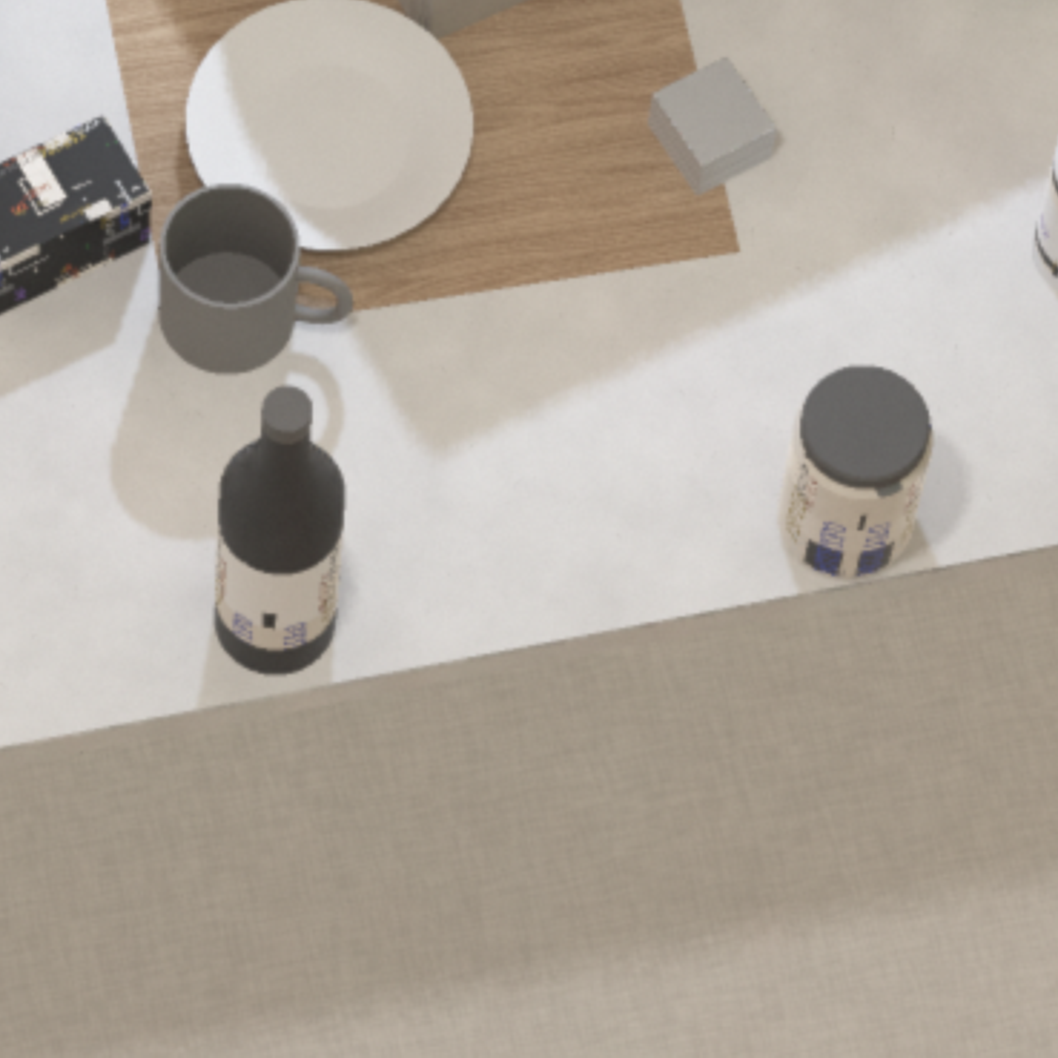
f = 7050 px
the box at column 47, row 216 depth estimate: 4.43 metres
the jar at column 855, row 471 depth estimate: 4.28 metres
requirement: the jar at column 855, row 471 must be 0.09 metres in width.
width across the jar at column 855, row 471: 0.08 metres
